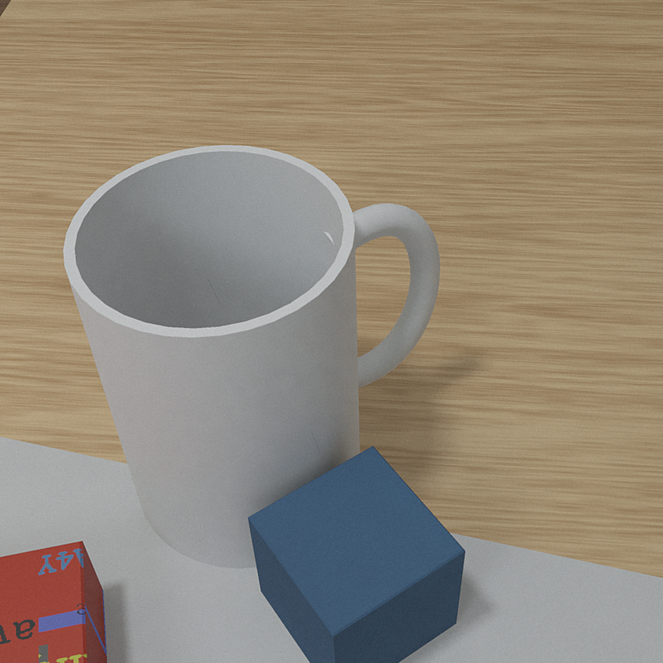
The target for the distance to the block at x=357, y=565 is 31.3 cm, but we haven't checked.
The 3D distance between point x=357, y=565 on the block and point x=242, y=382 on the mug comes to 6.1 cm.
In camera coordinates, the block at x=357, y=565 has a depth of 26.5 cm.
